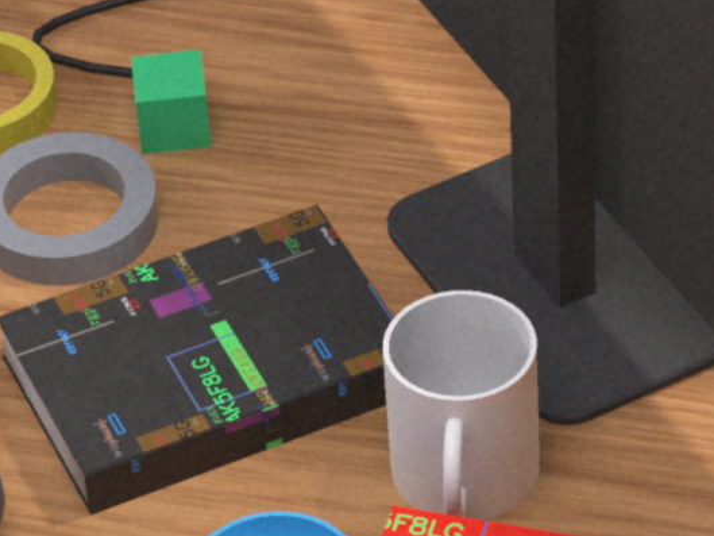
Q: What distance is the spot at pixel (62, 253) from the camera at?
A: Its depth is about 7.3 feet.
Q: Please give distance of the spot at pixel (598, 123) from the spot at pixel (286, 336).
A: Estimated: 0.7 feet.
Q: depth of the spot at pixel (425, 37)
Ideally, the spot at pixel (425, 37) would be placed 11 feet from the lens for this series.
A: Maybe 7.8 feet.
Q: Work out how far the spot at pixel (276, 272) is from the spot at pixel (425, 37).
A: Straight line: 0.9 feet.
